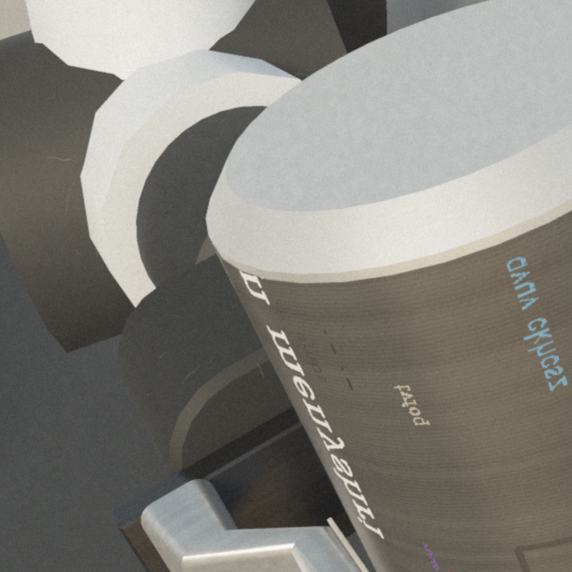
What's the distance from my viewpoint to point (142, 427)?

Roughly 51 centimeters

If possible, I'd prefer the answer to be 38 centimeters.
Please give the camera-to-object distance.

Roughly 51 centimeters

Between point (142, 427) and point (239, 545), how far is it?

Roughly 36 centimeters

